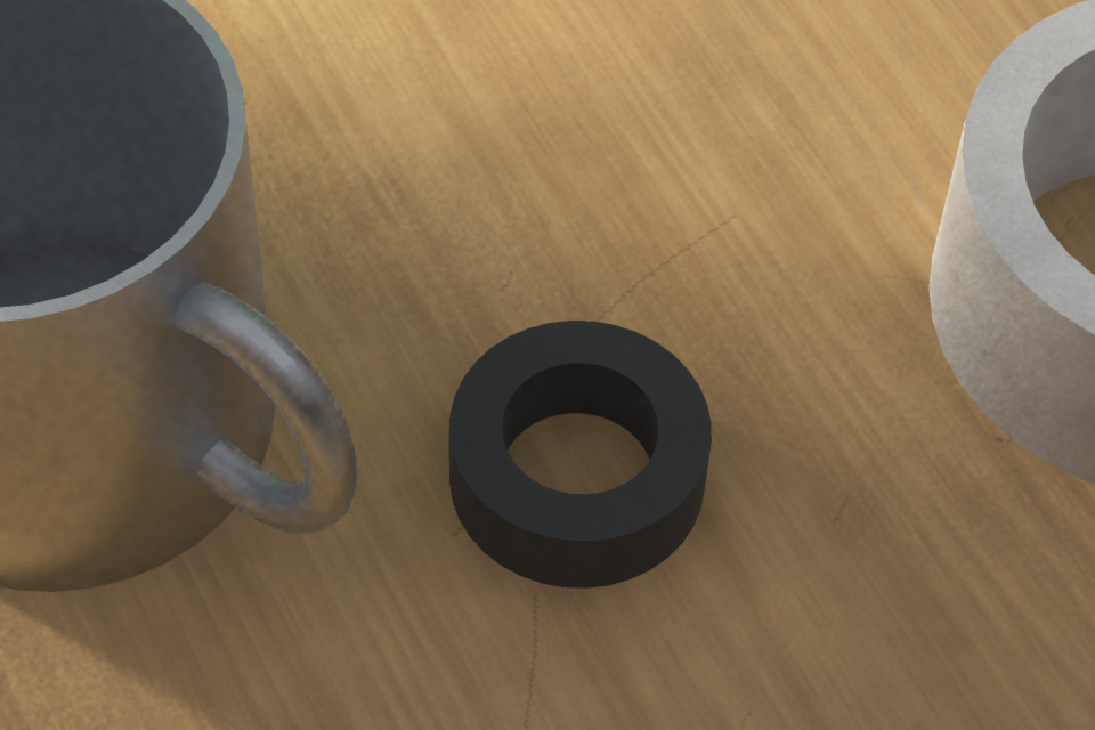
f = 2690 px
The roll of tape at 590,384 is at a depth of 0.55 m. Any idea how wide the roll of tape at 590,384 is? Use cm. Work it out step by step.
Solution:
Depth: about 55.0 cm (your figure)
Endpoints: (449, 454), (708, 454)
Span in pixels = 708 - 449 = 259 px
True span = depth * span in pixels / focal length = 55.0 * 259 / 2690 = 5.3 cm
